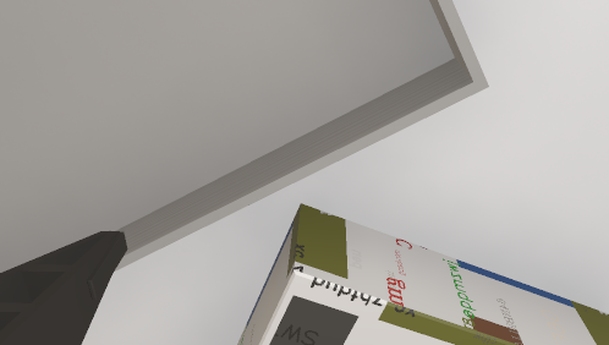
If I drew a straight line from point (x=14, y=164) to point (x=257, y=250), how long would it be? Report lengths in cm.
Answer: 8.7
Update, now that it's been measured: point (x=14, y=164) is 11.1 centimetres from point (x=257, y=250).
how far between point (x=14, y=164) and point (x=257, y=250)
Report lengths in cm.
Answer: 11.1
